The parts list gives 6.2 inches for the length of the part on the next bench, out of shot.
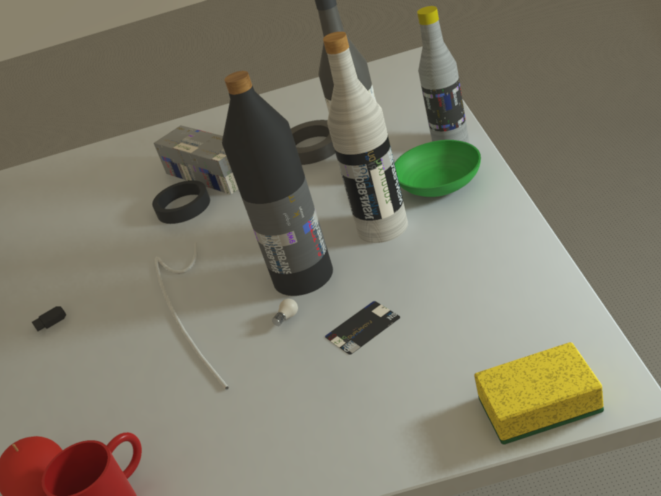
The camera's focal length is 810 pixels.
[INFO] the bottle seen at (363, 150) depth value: 42.7 inches
